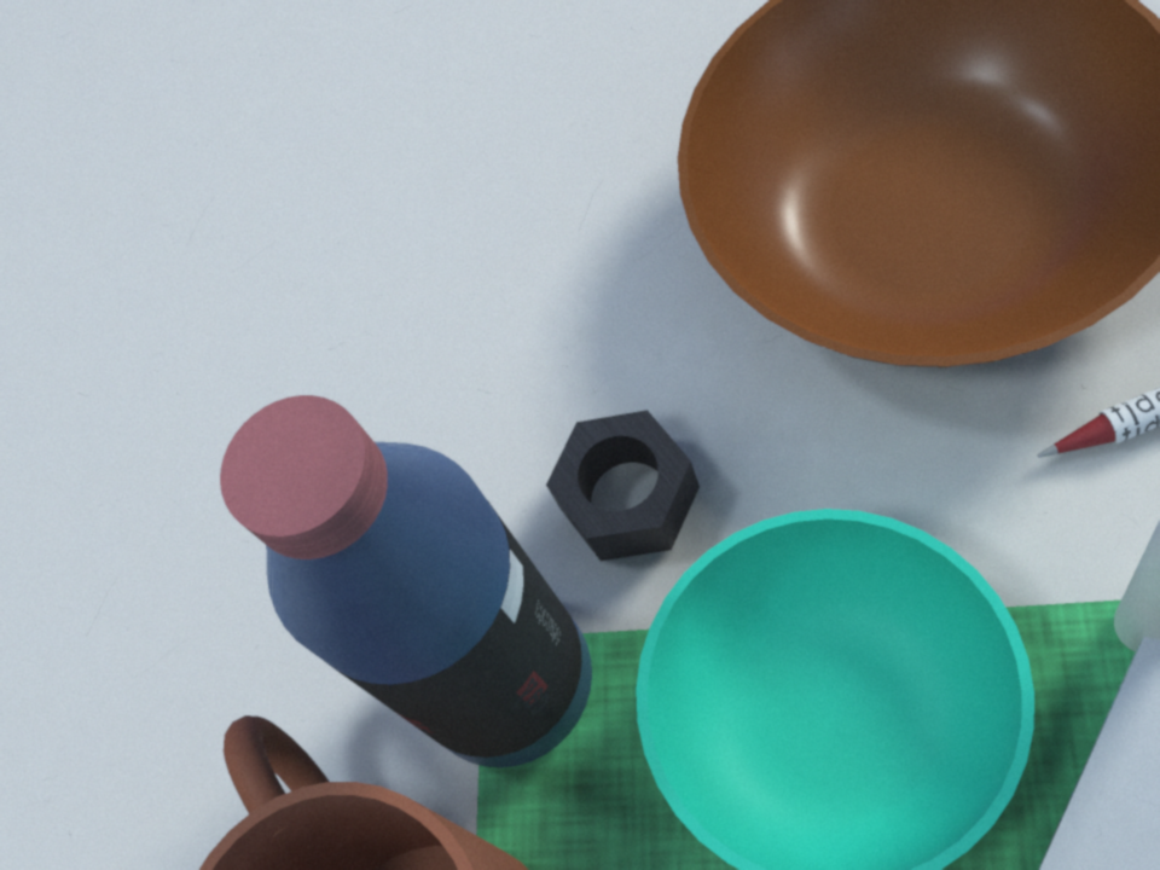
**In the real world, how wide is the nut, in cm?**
3.9 centimetres

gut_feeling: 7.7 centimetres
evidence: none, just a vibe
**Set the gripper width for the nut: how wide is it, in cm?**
3.9 centimetres

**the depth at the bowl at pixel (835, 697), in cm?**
37.5 centimetres

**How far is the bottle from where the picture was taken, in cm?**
28 centimetres

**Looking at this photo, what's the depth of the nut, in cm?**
41.5 centimetres

